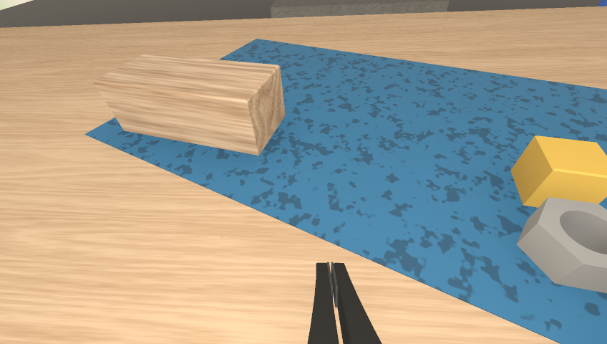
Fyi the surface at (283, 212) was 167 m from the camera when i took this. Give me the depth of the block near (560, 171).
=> 140 millimetres
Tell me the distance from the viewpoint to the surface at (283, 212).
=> Roughly 167 millimetres. The 167 m figure must have the wrong number or unit.
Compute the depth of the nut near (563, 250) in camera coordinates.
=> 121 millimetres
